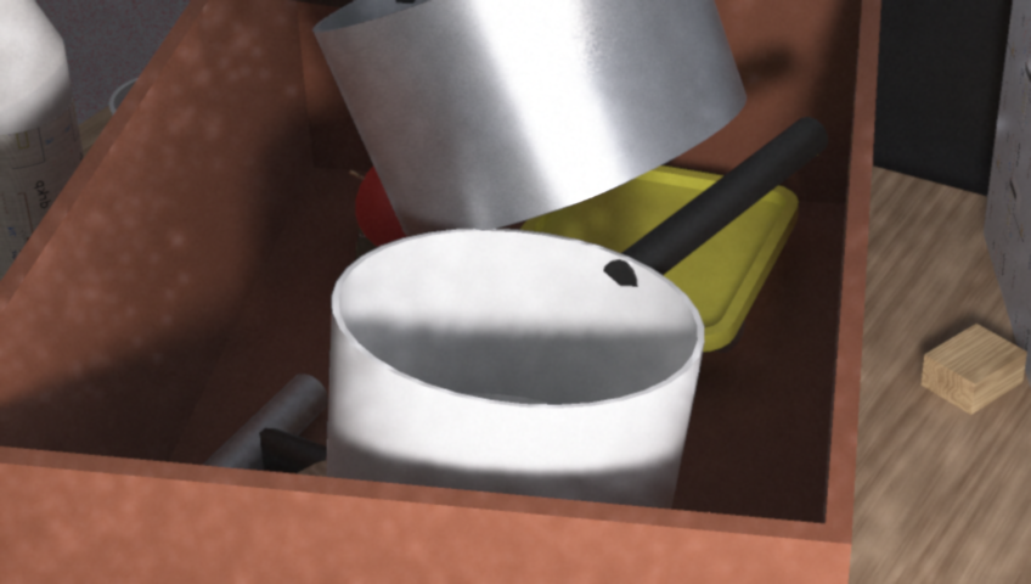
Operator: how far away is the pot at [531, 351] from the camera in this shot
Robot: 39 inches
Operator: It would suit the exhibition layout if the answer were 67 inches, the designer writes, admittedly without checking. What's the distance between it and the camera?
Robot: 39 inches
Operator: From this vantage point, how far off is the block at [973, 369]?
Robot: 46 inches
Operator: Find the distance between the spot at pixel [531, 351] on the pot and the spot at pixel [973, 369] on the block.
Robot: 12 inches
